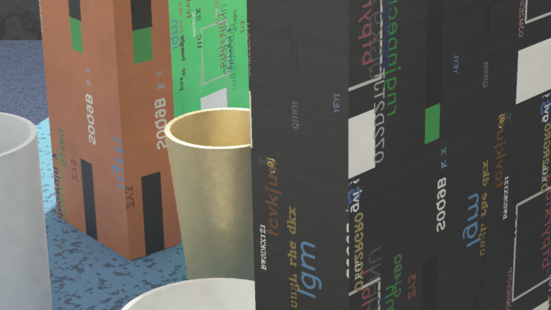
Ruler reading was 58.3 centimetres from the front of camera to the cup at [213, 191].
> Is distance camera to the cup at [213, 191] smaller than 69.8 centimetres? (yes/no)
Yes
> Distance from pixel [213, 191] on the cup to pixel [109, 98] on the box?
7.7 centimetres
